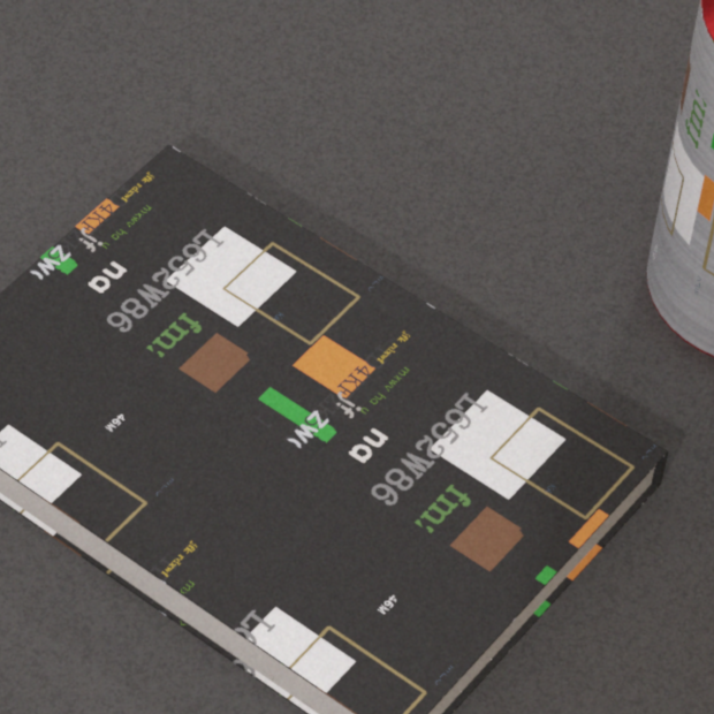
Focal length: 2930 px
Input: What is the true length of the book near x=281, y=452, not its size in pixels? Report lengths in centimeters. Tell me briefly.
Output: The longest visible dimension of the book near x=281, y=452 is 18.4 centimeters.
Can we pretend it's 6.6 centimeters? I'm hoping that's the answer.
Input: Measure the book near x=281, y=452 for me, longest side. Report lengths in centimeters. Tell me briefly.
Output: The overall length of the book near x=281, y=452 works out to 18.4 centimeters.
